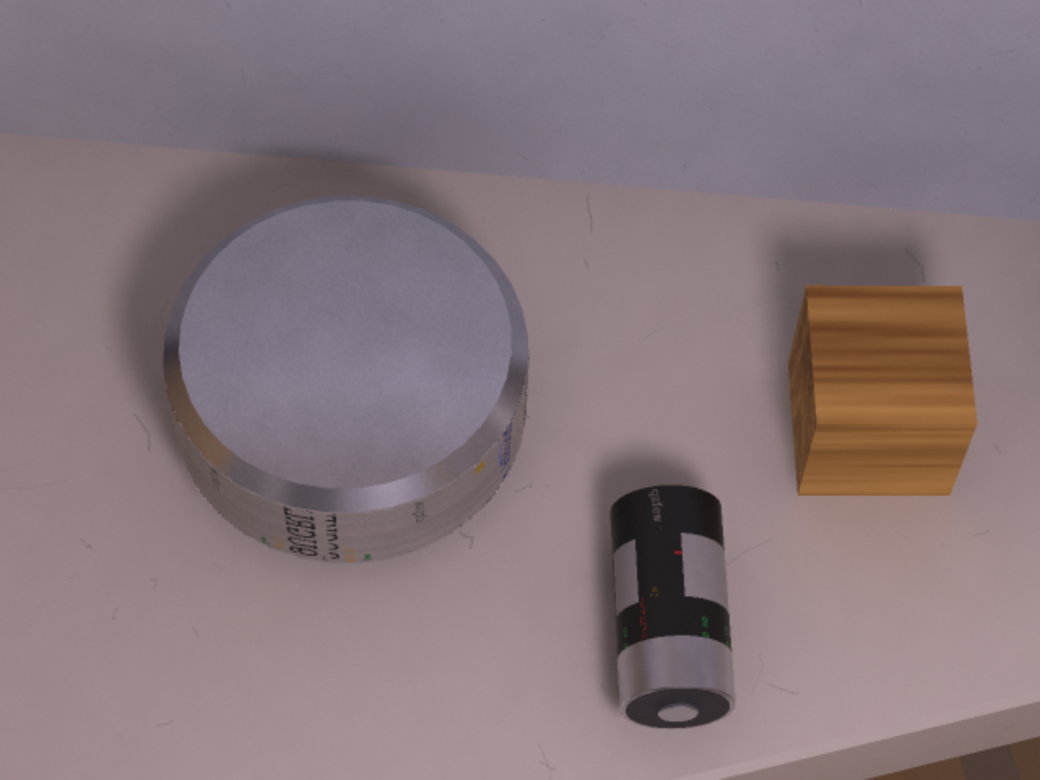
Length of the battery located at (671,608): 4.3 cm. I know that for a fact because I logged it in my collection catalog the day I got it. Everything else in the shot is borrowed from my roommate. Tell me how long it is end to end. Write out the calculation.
Physical size ≈ 4.3 cm (your figure)
So the length is 4.3 cm.
